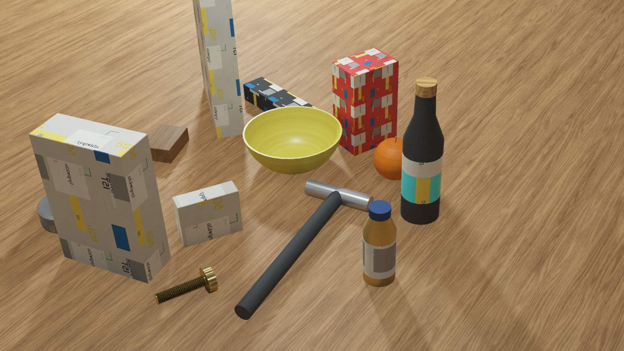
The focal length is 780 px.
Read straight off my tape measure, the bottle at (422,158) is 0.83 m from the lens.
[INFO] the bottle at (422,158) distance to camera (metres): 0.83
